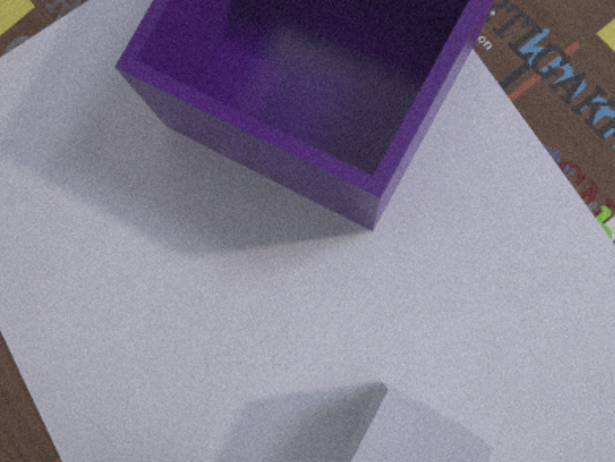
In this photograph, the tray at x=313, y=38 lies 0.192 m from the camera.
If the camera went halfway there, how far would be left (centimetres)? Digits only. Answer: 9.6
